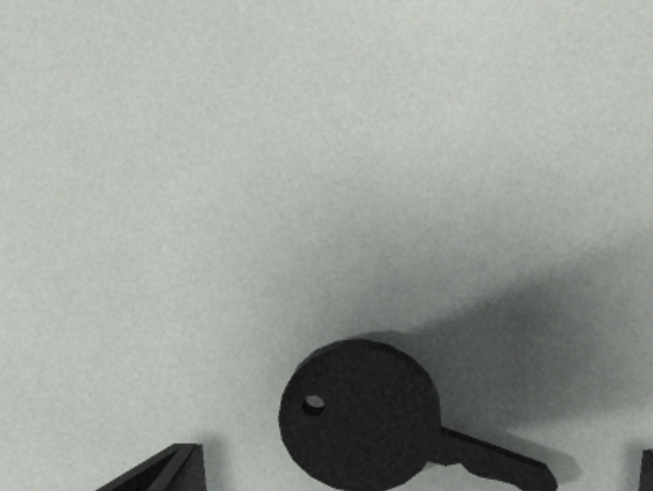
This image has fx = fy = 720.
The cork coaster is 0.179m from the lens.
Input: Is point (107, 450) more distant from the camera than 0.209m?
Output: nope
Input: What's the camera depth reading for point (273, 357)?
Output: 0.125m
